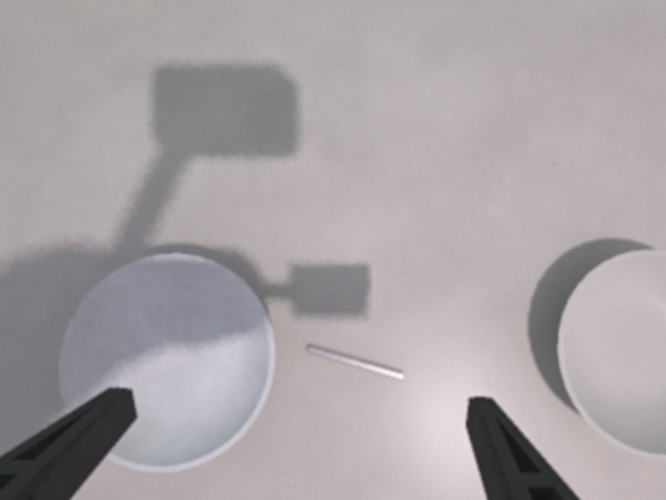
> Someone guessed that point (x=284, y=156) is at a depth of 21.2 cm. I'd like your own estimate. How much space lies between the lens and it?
It's 24.8 cm away.
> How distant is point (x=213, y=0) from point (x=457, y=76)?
Roughly 16.9 cm.
